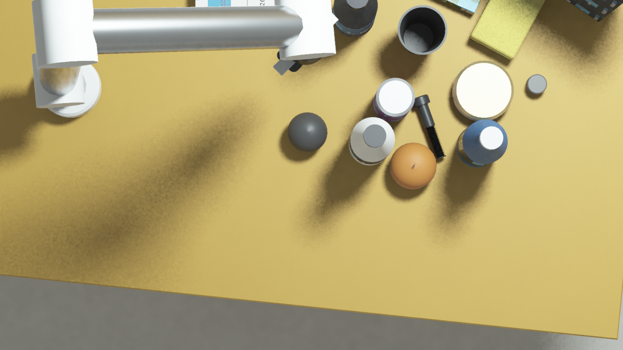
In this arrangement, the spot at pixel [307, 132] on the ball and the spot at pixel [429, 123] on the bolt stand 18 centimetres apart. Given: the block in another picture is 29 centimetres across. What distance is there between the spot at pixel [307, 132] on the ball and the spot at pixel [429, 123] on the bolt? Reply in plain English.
As the crow flies, the spot at pixel [307, 132] on the ball to the spot at pixel [429, 123] on the bolt is 18 centimetres.
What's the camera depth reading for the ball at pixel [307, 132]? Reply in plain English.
The depth of the ball at pixel [307, 132] is 294 centimetres.
